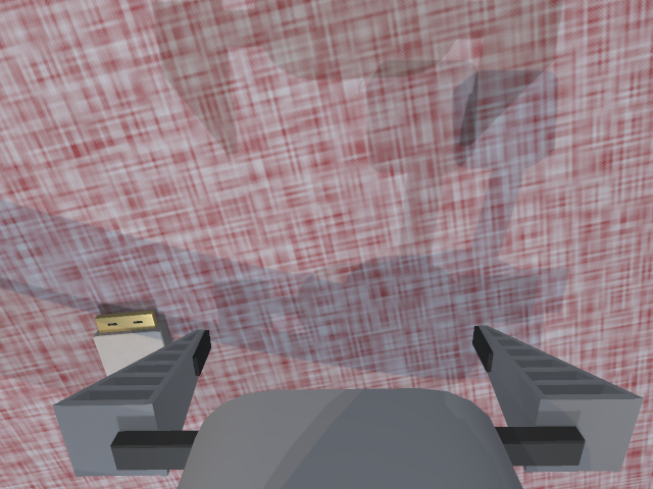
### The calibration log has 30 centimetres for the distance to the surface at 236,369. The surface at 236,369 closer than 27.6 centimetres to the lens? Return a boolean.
False

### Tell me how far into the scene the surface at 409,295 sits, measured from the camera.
Around 27.8 centimetres.

